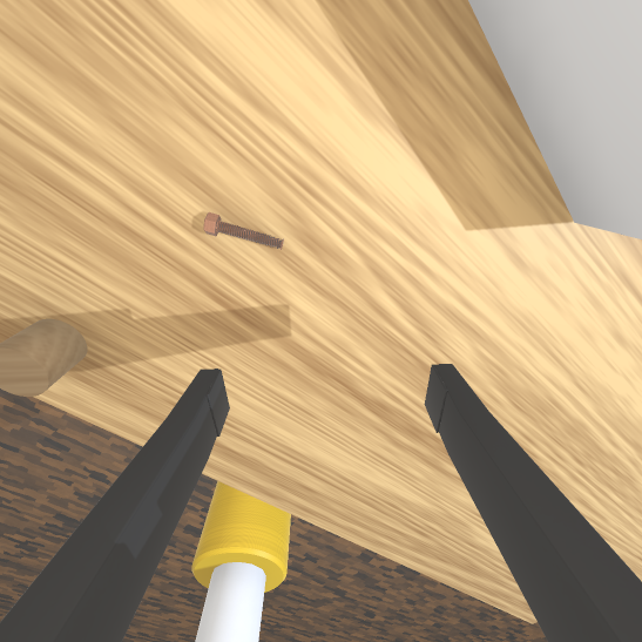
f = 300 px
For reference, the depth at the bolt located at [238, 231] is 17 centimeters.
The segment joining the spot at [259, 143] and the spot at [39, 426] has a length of 161 centimeters.
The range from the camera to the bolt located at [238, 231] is 17 centimeters.
